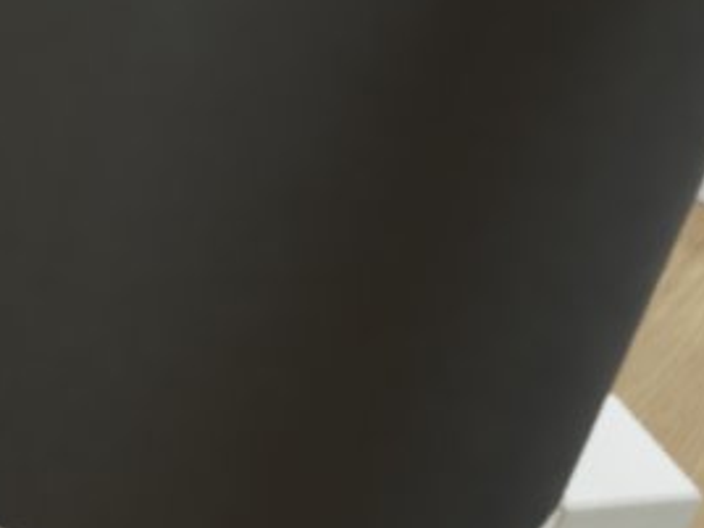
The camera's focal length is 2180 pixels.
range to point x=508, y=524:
20.5 centimeters
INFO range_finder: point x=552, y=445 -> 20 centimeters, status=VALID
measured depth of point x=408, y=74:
16.4 centimeters
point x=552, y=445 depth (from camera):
20 centimeters
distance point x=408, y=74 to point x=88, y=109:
2.5 centimeters
